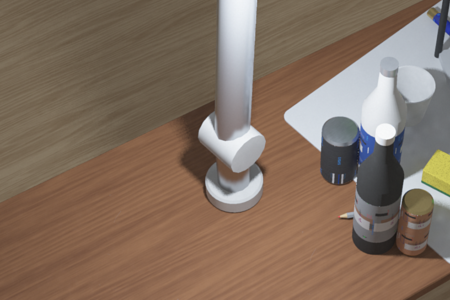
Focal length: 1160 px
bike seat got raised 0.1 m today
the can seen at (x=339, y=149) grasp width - 0.06 m.
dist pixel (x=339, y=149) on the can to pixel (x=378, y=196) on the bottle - 0.17 m.
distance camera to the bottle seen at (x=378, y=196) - 1.85 m.
